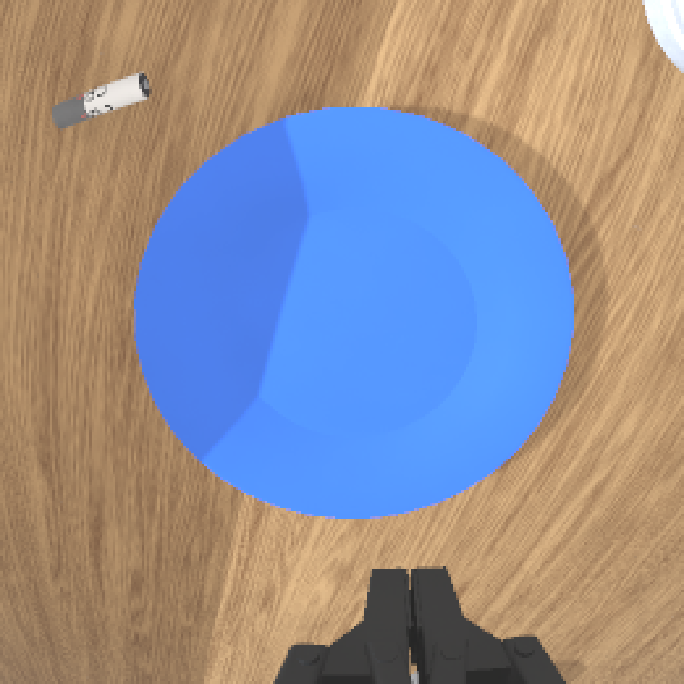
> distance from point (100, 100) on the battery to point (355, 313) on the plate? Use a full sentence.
Point (100, 100) on the battery and point (355, 313) on the plate are 17.1 cm apart.
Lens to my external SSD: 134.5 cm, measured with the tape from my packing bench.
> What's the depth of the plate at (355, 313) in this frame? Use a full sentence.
In camera coordinates, the plate at (355, 313) has a depth of 25.4 cm.
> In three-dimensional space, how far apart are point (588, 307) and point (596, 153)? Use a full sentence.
The 3D distance between point (588, 307) and point (596, 153) comes to 8.8 cm.
